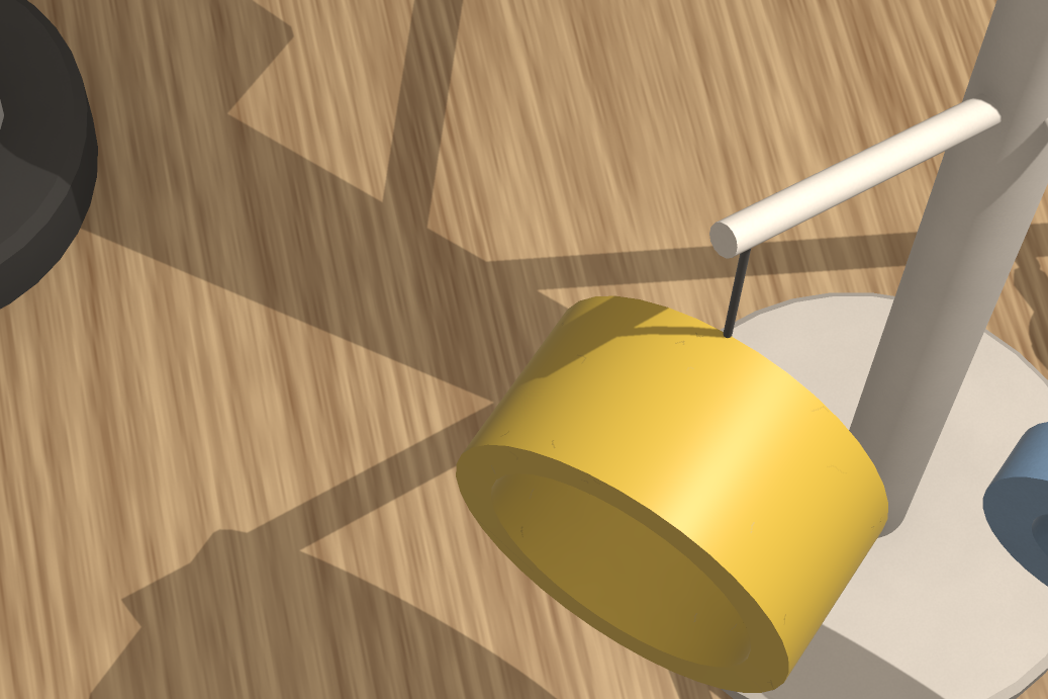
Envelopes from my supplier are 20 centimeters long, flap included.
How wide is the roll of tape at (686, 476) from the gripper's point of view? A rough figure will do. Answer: 9 centimeters
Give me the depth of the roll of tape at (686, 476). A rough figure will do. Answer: 57 centimeters
